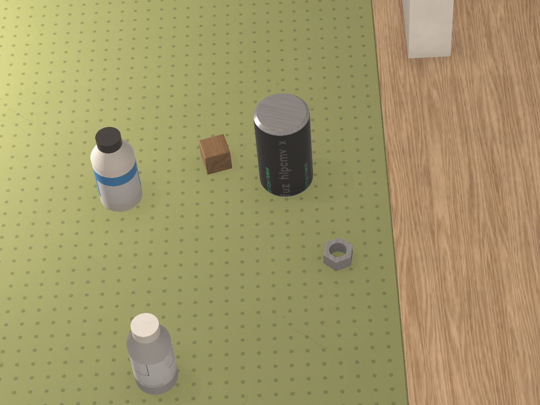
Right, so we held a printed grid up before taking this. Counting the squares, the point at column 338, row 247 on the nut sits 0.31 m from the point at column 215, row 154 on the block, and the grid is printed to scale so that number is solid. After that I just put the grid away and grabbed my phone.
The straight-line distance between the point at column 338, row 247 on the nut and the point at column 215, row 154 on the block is 0.31 m.
